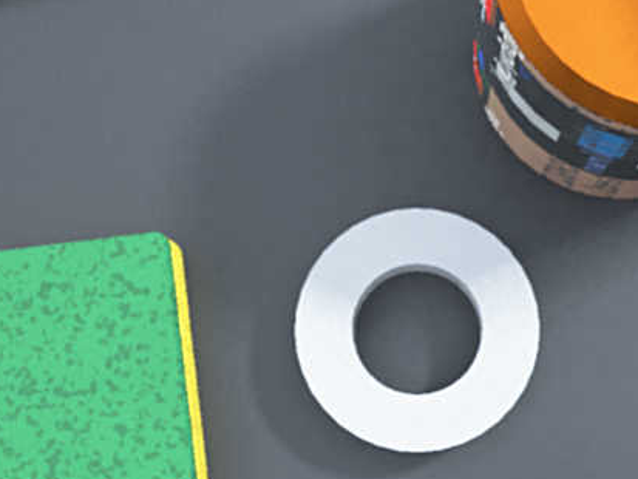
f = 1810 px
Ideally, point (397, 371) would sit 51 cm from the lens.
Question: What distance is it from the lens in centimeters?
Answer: Around 45 cm.

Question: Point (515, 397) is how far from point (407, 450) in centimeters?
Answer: Around 3 cm.

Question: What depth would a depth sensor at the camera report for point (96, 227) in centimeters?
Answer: Around 46 cm.

